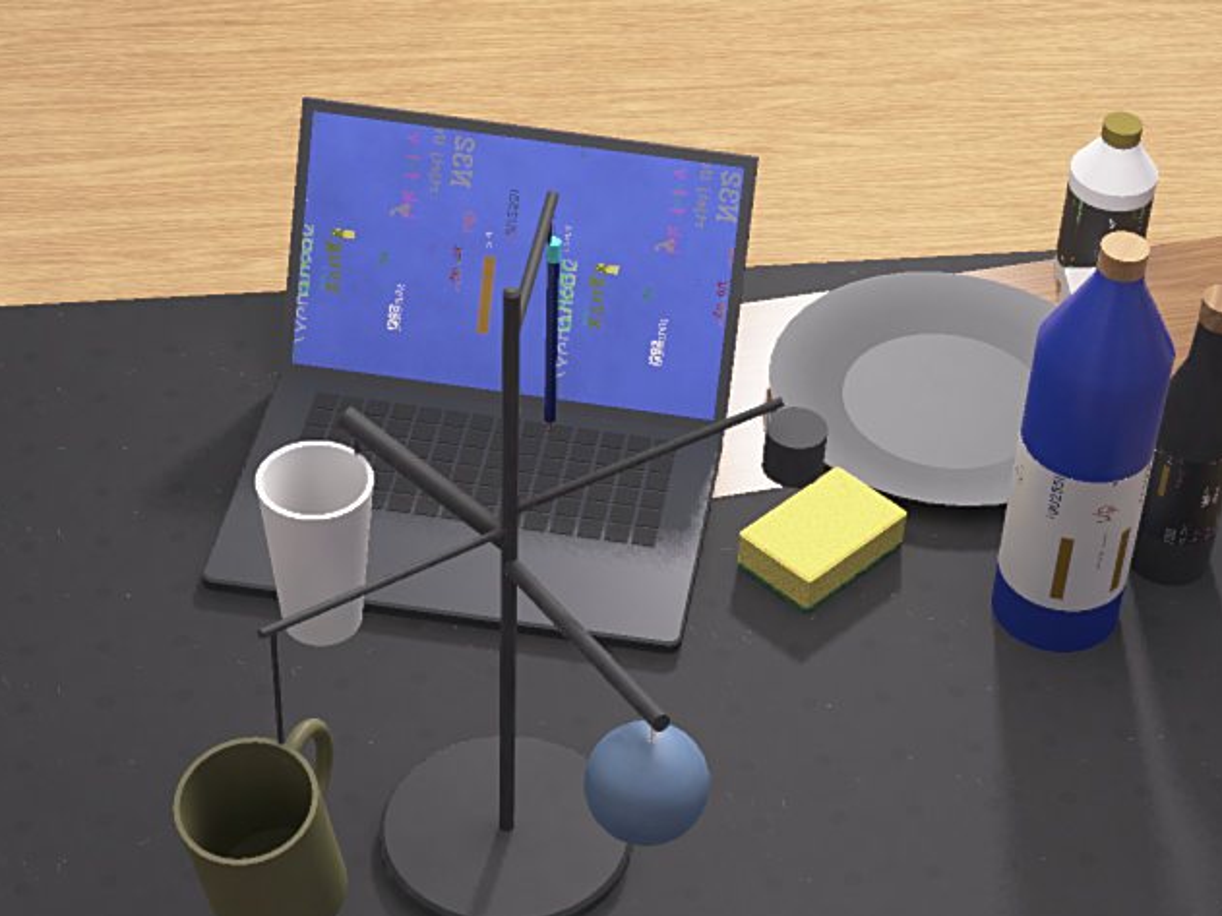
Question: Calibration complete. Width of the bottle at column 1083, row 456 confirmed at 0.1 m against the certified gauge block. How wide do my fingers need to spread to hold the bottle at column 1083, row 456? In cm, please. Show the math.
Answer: Physical size = 10.0 cm (your figure)
Answer: 10.0 cm
